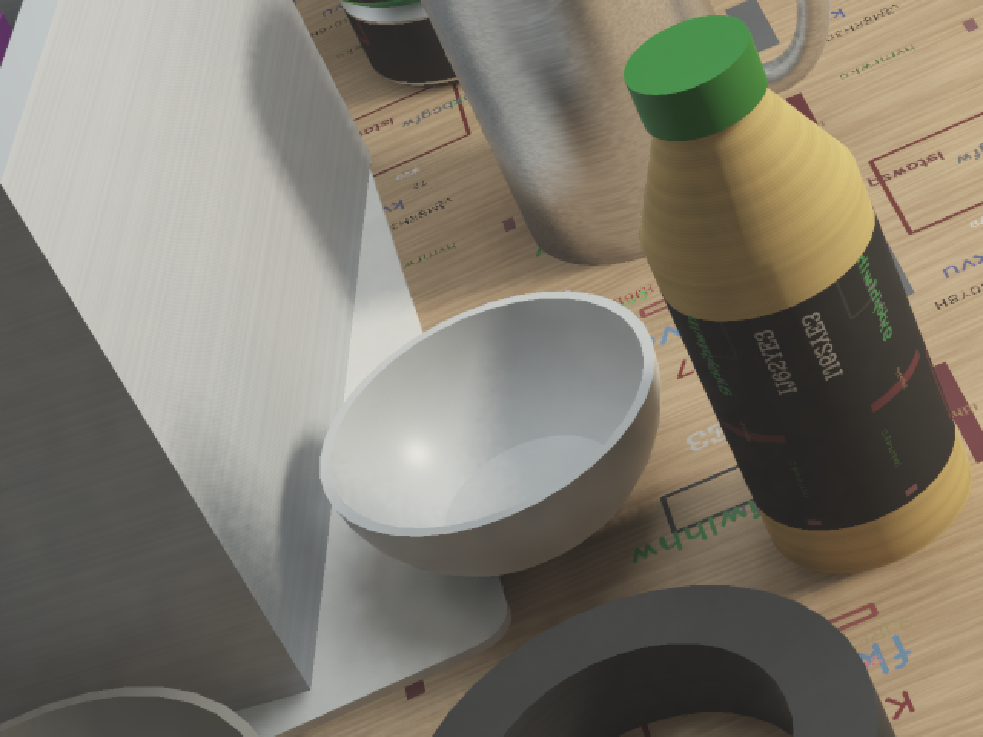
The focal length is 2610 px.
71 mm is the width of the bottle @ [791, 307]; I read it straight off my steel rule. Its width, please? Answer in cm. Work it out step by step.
Physical span ≈ 7.1 cm (your figure)
There's nothing to calculate: the width is 7.1 cm.
